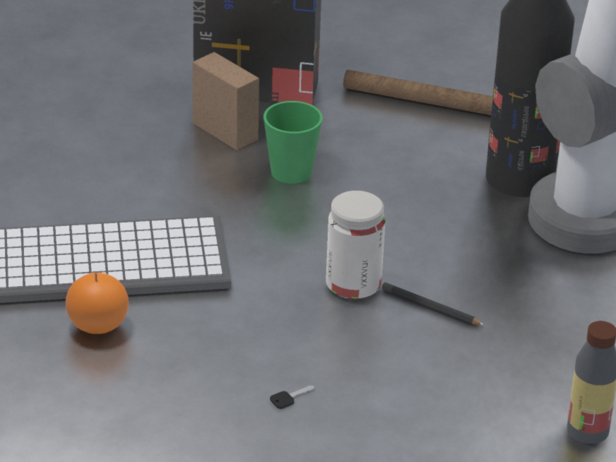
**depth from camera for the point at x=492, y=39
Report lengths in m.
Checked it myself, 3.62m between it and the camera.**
3.62m.

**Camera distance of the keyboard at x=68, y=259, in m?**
3.03m.

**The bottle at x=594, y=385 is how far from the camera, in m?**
2.7m.

